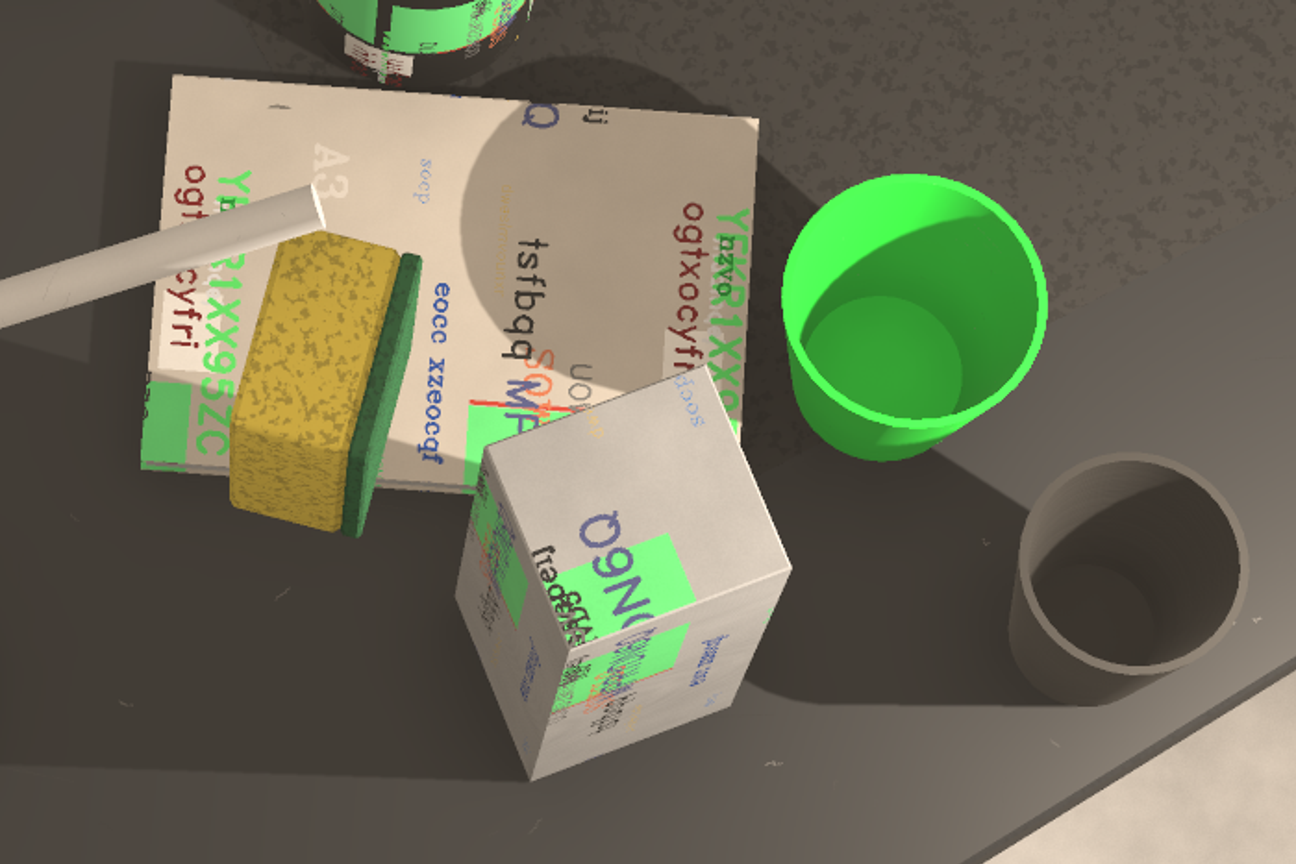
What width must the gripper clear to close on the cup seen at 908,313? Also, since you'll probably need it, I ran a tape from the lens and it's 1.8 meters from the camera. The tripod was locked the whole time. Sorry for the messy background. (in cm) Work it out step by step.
Depth ~ 180.0 cm (from the question)
Opposite edges: (792, 382), (1020, 230)
Size in the image = sqrt((1020 - 792)**2 + (382 - 230)**2) = 274 px
Focal length ~ 5250 px
Physical size = depth * size in the image / focal length = 180.0 * 274 / 5250 = 9.4 cm
